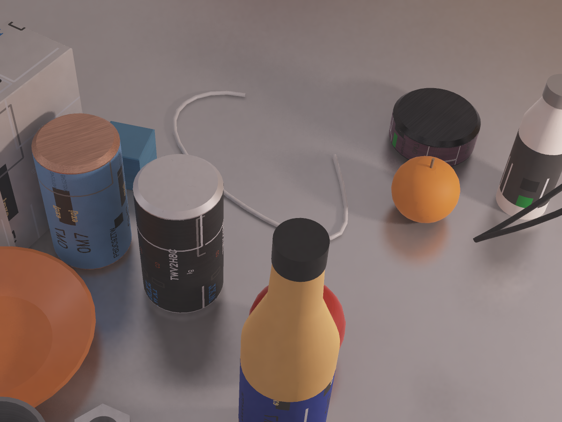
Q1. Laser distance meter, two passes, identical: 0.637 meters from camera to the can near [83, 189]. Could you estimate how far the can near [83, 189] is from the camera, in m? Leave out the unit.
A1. 0.637

